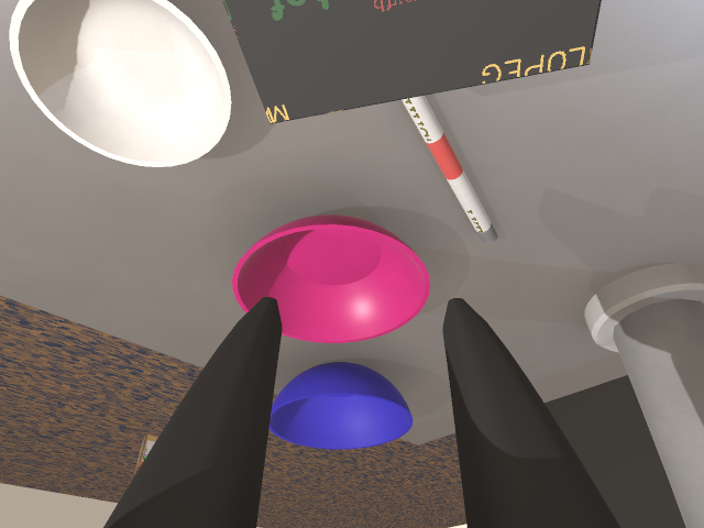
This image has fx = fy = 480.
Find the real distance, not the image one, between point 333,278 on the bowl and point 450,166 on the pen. 11.8 cm
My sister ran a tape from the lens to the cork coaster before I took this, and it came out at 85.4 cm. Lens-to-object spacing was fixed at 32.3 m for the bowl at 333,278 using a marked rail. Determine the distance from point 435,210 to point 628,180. 10.7 cm
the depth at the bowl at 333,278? I think there's been a mix-up: it looks like 32.3 cm, not 32.3 m.
